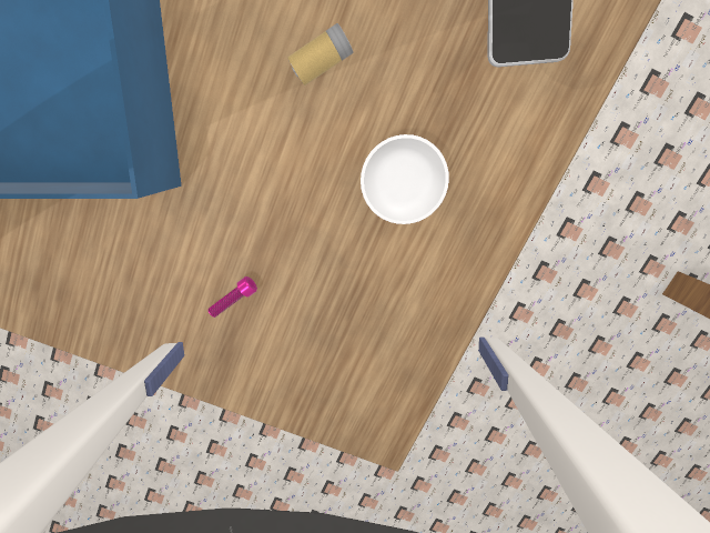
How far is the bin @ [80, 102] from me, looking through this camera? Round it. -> 0.39 m
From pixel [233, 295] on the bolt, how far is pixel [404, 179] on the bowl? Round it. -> 0.2 m
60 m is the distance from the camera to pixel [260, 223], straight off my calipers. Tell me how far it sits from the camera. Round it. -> Roughly 0.42 m. The 60 m figure must have the wrong number or unit.
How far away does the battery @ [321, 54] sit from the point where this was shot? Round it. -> 0.35 m
